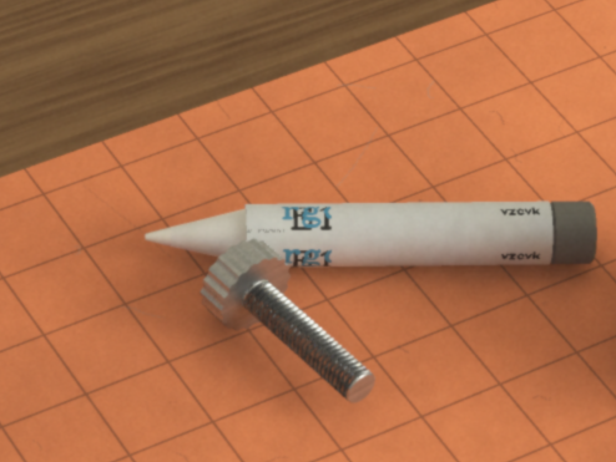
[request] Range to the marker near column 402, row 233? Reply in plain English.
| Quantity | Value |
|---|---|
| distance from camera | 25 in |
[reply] The marker near column 402, row 233 has a depth from the camera of 25 in.
